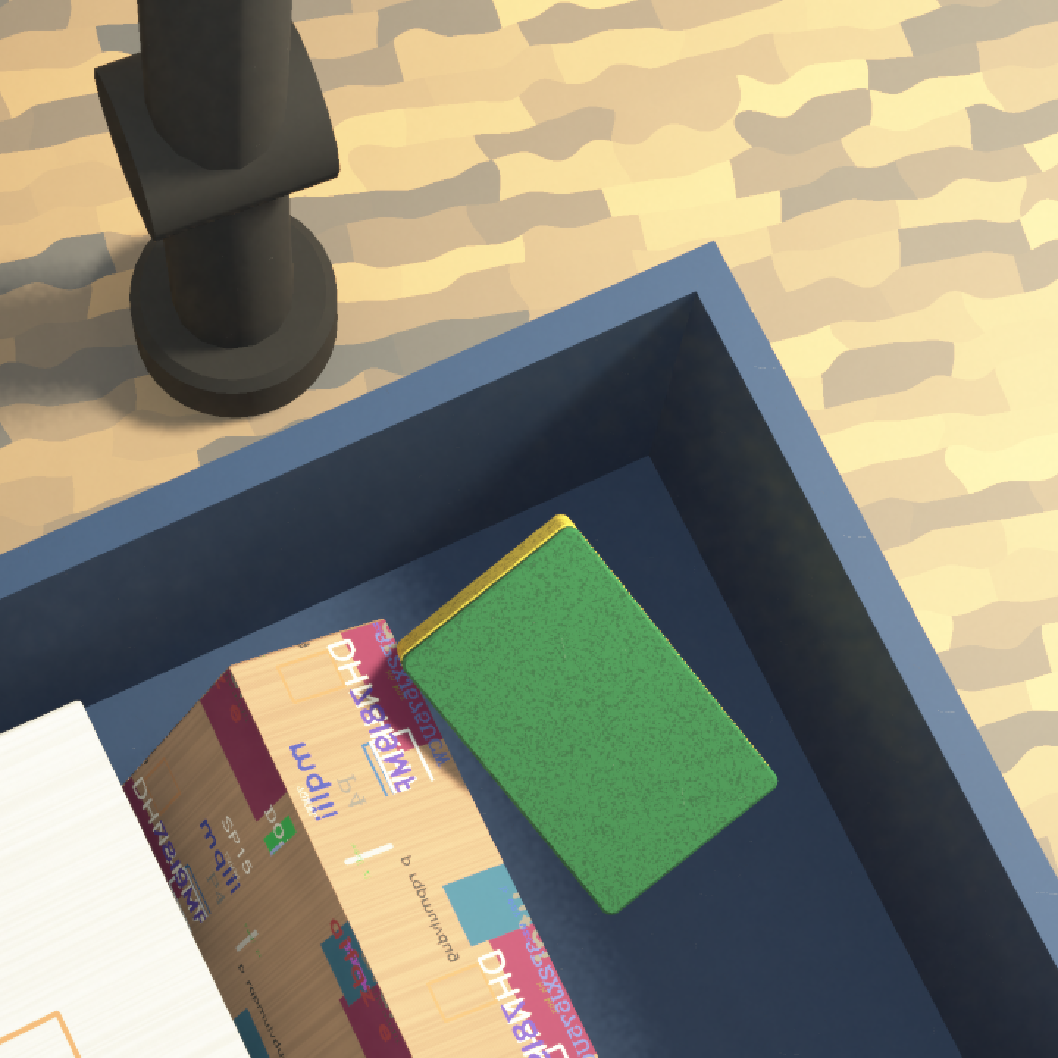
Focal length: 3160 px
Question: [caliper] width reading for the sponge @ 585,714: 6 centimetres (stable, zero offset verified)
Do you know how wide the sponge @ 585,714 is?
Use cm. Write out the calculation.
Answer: Real size ≈ 6.0 cm (given)
No estimate is needed, so the answer is 6.0 cm.
